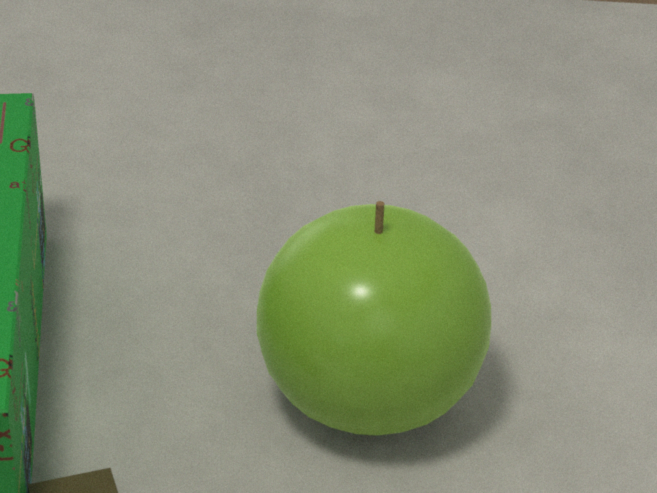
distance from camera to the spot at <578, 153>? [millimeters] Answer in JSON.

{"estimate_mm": 647}

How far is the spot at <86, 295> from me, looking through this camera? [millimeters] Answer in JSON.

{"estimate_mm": 567}

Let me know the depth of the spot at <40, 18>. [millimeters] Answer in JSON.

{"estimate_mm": 723}

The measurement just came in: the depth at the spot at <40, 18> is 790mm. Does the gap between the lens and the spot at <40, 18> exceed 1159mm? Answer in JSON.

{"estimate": false}

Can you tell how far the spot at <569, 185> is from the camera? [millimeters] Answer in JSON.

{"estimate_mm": 687}

